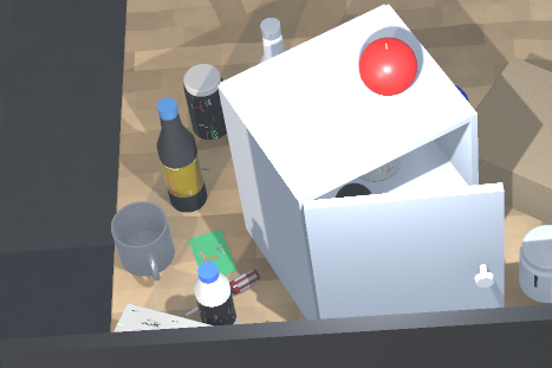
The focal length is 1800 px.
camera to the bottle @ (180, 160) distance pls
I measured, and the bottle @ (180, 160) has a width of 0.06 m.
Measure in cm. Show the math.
Physical span = 6.0 cm (given)
Edge pixels: (159, 159), (196, 150)
Span in pixels = √((196 - 159)² + (159 - 150)²) = 38 px
Distance = focal length · physical span / span in pixels = 1800 · 6.0 / 38 = 284.2 cm
